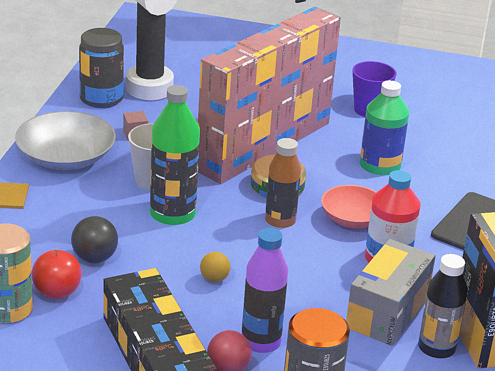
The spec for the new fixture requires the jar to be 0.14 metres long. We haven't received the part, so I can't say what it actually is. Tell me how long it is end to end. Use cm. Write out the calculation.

Depth ~ 216.4 cm
Edges: (101, 28), (101, 108)
Size in pixels = 108 - 28 = 80 px
Focal length ~ 1270 px
Actual size = depth * size in pixels / focal length = 216.4 * 80 / 1270 = 13.6 cm
